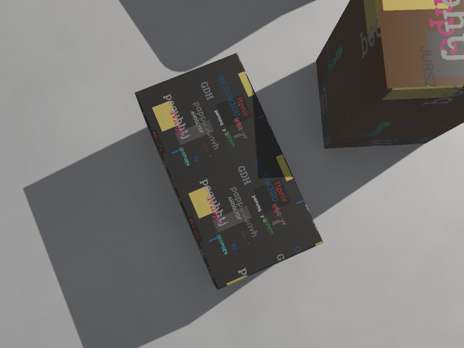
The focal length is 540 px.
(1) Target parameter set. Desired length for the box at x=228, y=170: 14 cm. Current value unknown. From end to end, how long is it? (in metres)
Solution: 0.122 metres
